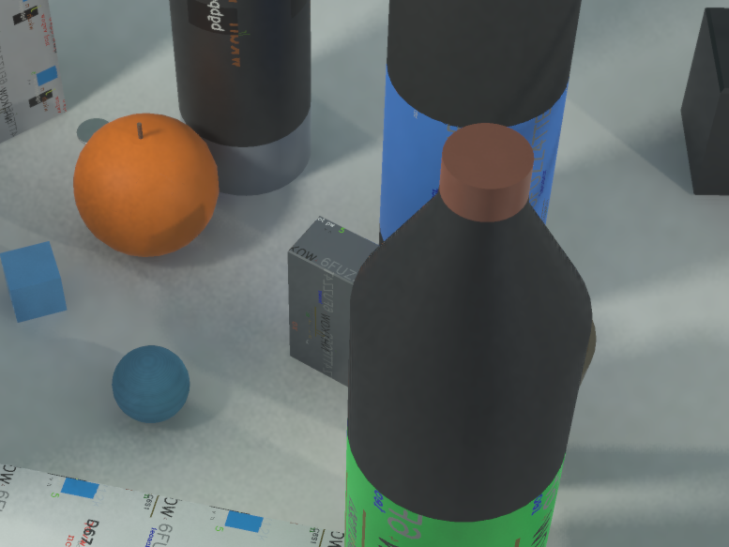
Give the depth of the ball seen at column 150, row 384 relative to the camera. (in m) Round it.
approximately 0.81 metres
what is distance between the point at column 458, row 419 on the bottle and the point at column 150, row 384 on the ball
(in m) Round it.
approximately 0.28 metres
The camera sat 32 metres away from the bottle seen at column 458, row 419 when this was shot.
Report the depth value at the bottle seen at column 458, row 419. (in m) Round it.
32 metres can't be right. It looks like about 0.58 metres.
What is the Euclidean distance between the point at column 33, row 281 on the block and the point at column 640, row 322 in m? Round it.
approximately 0.33 metres
